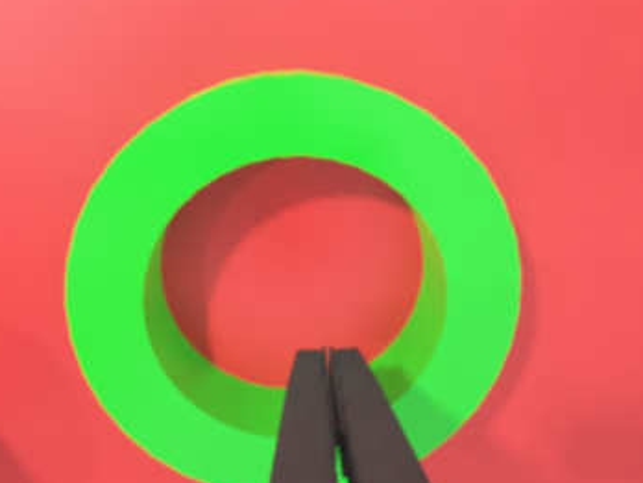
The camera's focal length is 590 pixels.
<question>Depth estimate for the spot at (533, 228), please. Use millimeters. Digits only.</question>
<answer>172</answer>
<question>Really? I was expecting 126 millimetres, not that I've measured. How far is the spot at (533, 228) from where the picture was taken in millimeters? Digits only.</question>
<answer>172</answer>
